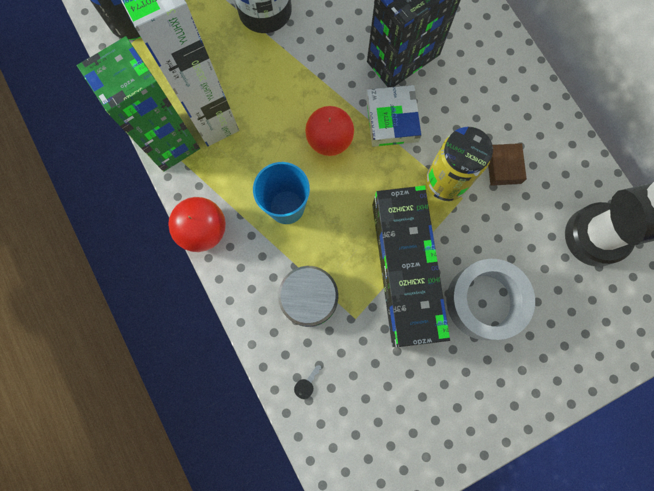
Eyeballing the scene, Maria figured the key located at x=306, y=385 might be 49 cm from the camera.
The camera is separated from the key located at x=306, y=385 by 74 cm.
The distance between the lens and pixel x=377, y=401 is 74 cm.
